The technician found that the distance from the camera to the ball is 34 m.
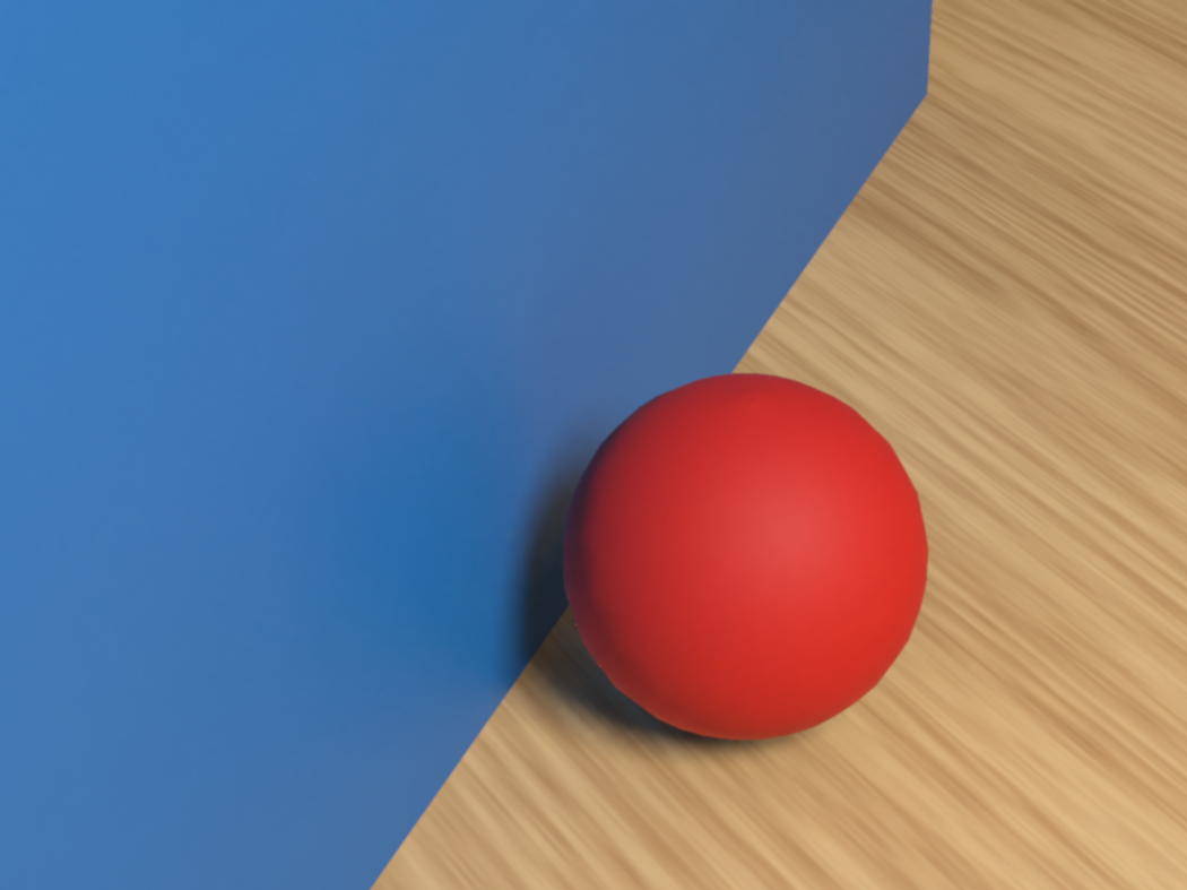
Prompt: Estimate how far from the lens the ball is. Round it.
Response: It looks closer to 34 centimeters, so I'd double-check that 34 m.

